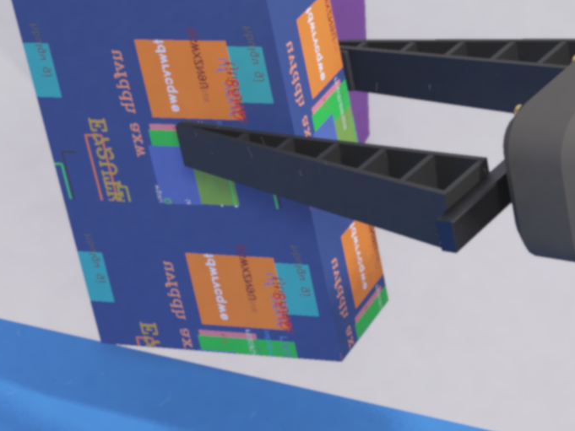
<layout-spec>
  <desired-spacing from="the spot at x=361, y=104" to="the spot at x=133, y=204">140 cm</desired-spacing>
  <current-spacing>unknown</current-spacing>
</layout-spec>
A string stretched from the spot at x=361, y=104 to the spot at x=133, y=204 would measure 165 cm.
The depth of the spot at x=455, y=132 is 252 cm.
